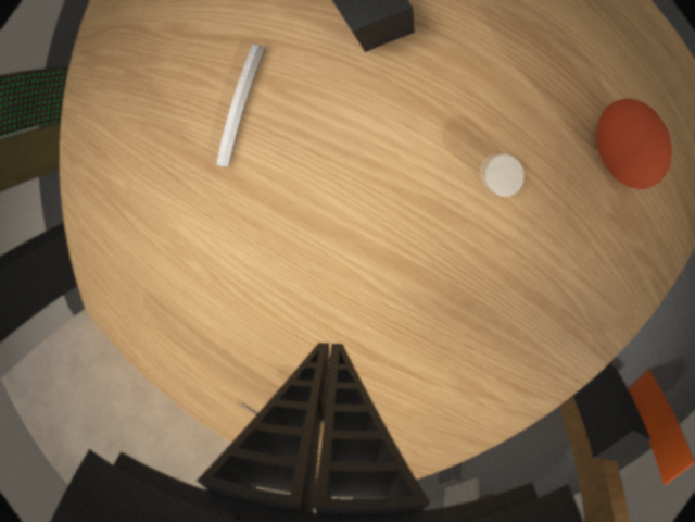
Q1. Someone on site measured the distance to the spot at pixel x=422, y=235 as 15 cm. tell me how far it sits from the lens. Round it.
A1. 15 cm

